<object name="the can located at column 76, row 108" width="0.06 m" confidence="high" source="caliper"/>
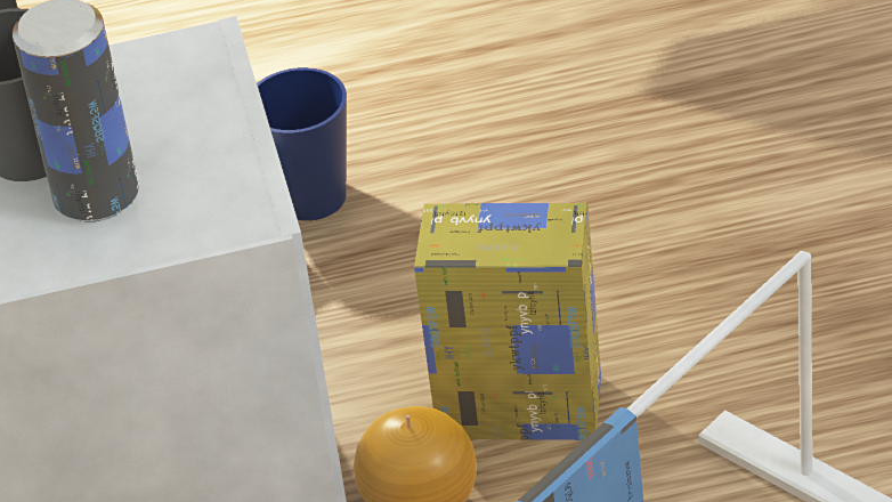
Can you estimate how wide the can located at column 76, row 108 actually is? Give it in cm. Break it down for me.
Actual size = 6.0 cm, as given
Answer: 6.0 cm
